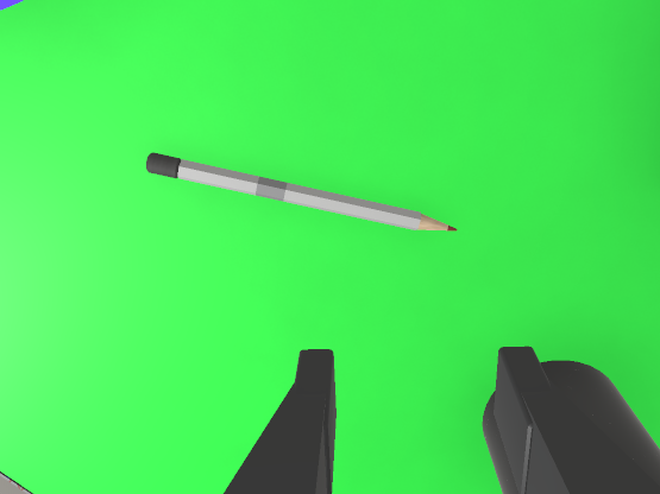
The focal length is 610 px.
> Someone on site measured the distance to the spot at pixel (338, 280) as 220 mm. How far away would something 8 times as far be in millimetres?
1760 mm
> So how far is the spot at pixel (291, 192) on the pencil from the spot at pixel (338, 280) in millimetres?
38 mm
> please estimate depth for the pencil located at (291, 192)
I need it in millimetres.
202 mm
